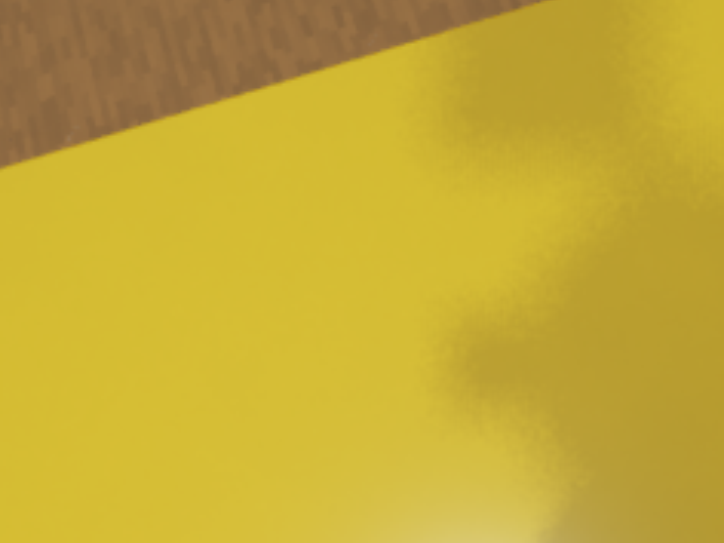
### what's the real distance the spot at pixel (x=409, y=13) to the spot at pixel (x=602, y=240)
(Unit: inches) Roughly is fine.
About 38 in.

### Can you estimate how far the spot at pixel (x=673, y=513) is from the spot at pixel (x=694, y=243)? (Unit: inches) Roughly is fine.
About 3 in.

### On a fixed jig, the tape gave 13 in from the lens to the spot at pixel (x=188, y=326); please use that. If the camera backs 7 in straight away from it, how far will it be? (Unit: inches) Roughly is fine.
20 in.

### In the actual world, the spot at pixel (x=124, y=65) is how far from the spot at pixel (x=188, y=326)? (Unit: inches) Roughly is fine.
About 39 in.

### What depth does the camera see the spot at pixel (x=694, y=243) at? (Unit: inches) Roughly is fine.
About 13 in.

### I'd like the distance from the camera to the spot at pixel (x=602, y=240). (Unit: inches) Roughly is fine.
About 13 in.

